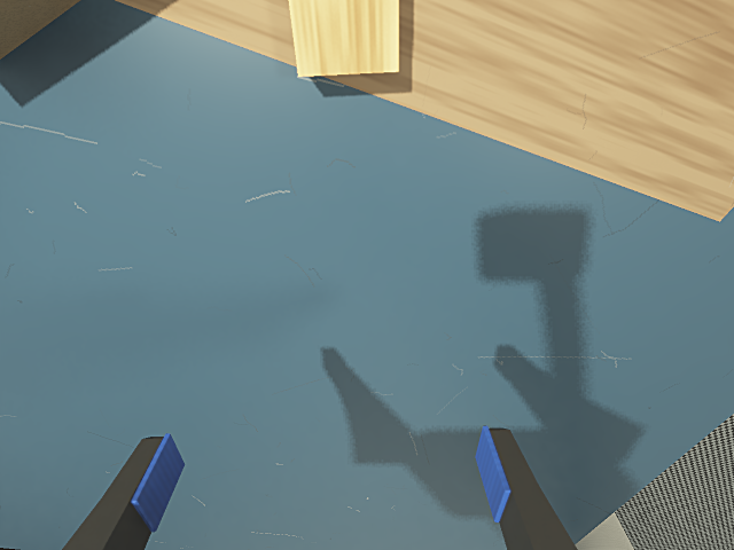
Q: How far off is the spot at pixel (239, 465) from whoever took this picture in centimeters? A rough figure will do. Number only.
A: 27
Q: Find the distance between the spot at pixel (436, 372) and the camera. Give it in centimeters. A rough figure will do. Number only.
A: 21
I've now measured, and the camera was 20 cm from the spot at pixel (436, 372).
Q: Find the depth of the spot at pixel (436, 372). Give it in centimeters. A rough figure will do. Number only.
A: 20
